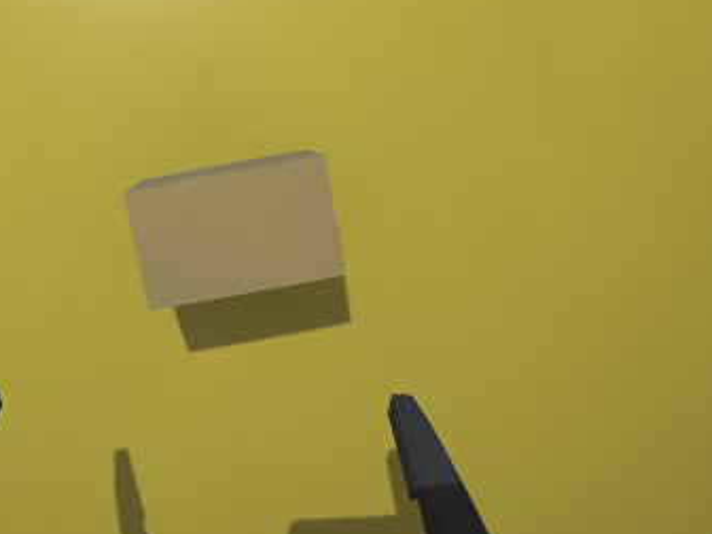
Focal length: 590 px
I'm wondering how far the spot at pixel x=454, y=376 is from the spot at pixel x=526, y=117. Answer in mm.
About 100 millimetres
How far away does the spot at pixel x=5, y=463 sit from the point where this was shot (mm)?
About 196 millimetres
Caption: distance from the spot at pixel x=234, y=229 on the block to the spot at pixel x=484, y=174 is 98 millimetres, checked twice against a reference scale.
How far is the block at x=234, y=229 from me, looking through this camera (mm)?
About 158 millimetres
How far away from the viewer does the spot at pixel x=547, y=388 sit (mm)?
About 238 millimetres
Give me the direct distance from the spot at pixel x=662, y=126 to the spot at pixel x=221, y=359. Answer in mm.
About 200 millimetres
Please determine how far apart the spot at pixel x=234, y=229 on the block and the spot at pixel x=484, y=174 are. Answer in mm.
98 millimetres
